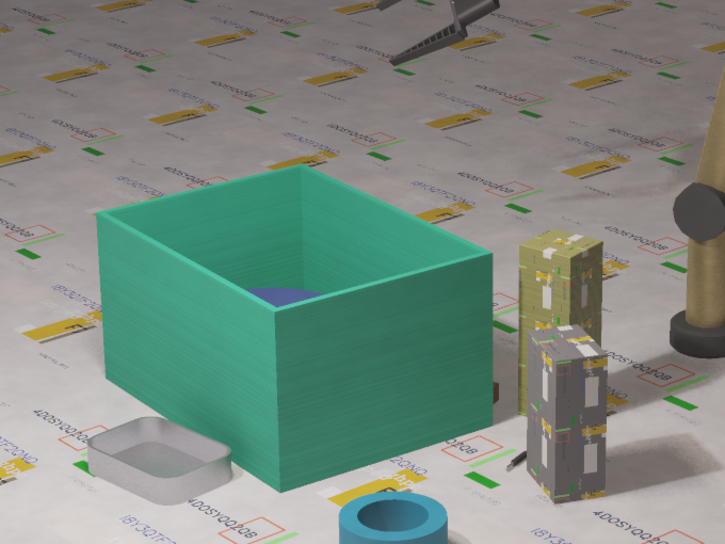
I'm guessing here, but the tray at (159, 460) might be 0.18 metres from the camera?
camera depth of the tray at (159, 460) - 2.91 metres
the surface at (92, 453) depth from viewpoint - 2.87 metres
